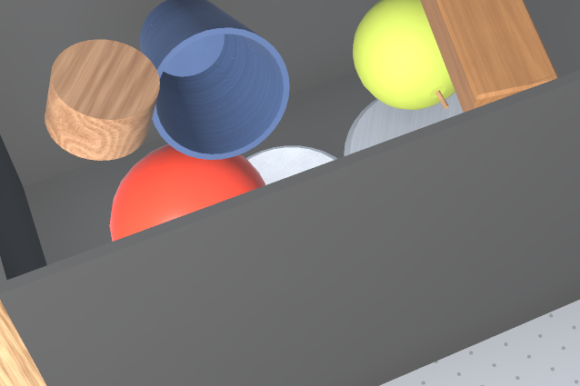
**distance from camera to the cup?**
61 centimeters, roughly.

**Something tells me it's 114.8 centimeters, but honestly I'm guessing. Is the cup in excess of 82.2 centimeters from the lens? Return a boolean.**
False

